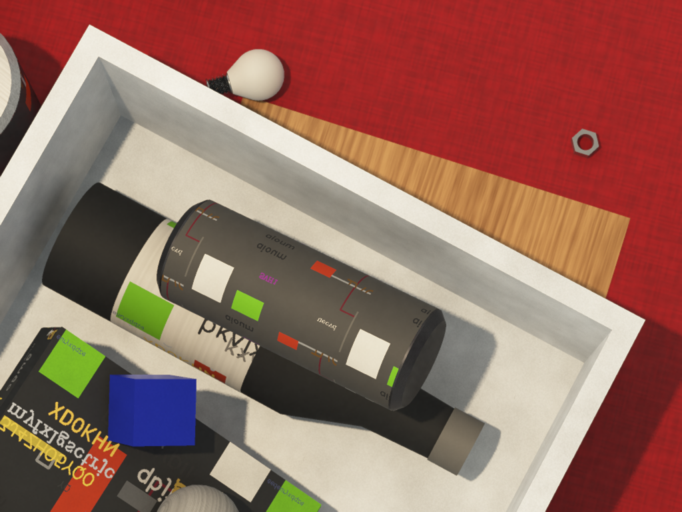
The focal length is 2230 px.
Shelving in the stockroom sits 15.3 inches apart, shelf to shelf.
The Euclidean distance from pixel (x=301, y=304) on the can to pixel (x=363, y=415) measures 3.8 inches.
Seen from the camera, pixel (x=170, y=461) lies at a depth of 42.7 inches.
